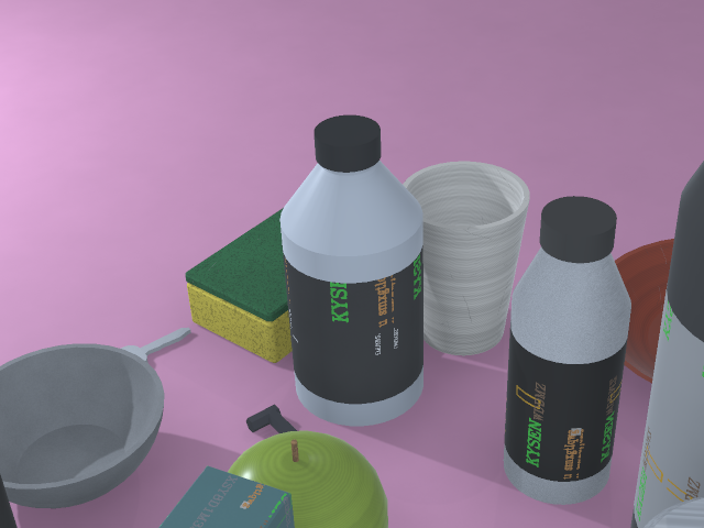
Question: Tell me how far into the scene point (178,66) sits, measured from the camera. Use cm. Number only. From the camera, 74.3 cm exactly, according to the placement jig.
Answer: 74.3

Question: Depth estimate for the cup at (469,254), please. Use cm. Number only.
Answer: 44.9

